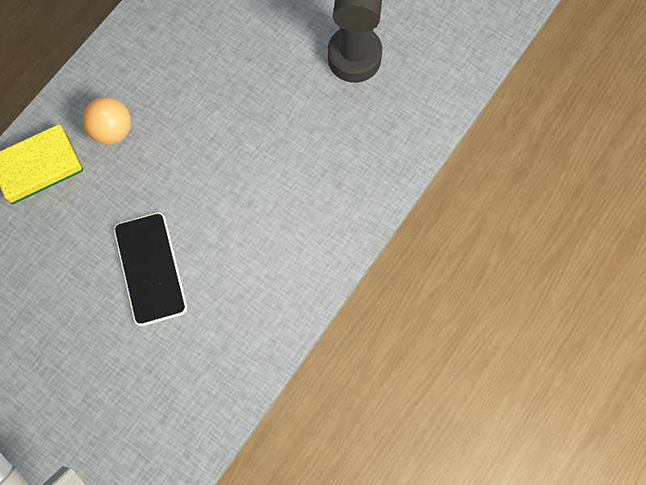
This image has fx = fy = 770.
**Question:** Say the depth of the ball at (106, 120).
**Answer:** 1070mm

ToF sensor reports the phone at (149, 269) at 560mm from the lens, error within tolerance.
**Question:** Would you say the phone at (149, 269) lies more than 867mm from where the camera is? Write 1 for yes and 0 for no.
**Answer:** 0

